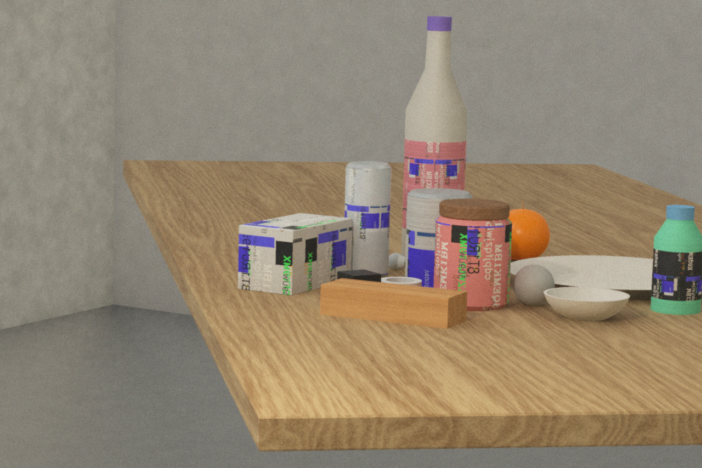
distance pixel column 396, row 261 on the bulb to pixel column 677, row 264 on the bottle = 0.38 m
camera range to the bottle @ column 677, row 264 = 2.16 m
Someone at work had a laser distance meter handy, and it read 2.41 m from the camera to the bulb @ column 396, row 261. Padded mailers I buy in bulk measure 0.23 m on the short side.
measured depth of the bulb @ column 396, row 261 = 2.41 m
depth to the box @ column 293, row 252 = 2.22 m
